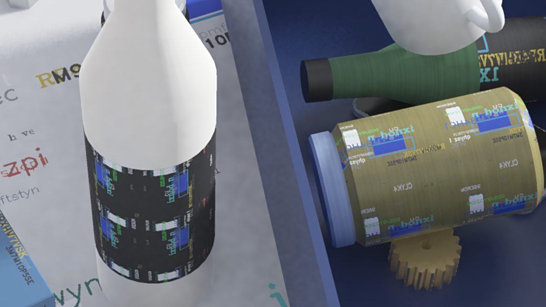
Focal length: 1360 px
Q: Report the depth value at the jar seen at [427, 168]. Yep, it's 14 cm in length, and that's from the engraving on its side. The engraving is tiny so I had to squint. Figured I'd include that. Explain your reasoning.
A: True size ≈ 14.0 cm (as stated)
Endpoints: (318, 192), (537, 144)
Apparent size = √((537 - 318)² + (192 - 144)²) = 224 px
Depth = focal length · true size / apparent size = 1360 · 14.0 / 224 = 85.0 cm
